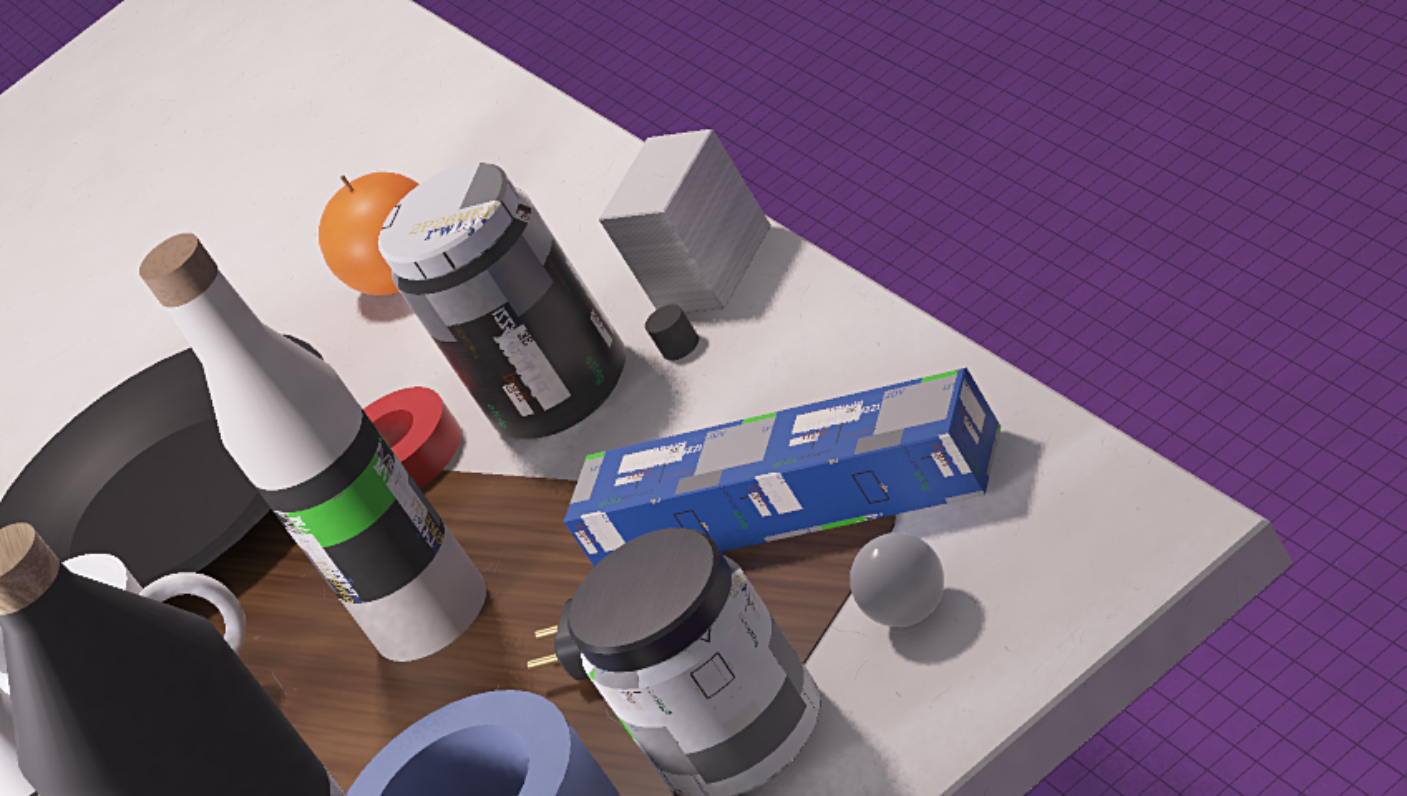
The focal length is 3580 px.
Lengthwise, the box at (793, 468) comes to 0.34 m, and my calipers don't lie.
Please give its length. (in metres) 0.34 m
